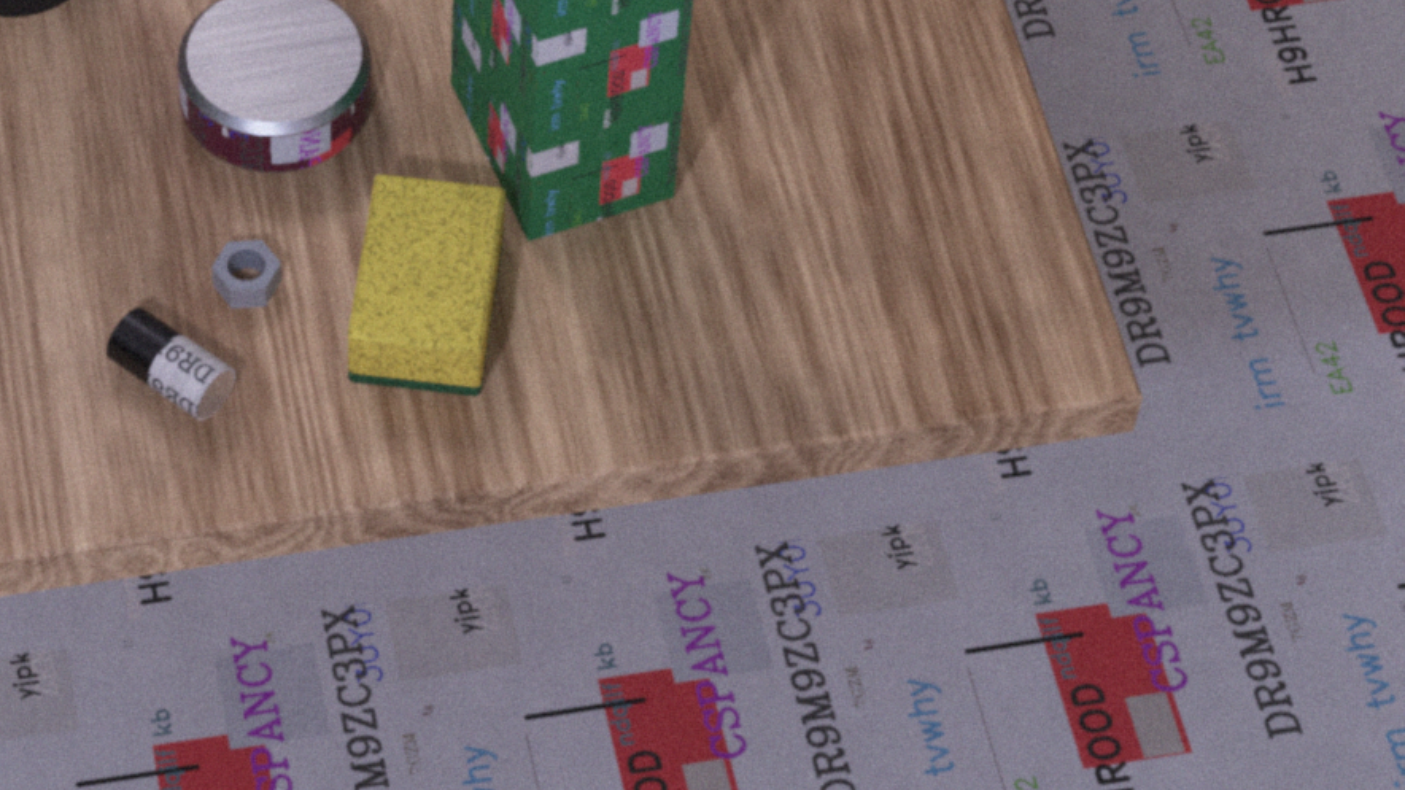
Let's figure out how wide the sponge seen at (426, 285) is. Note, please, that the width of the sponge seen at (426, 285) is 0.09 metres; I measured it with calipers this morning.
0.09 metres.
